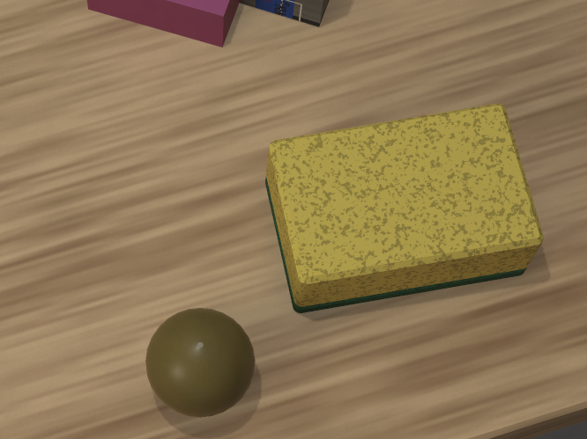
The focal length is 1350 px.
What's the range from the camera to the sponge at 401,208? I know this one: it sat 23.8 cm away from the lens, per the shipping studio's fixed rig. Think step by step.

Depth ≈ 23.8 cm (from the question)
So the depth is 23.8 cm.
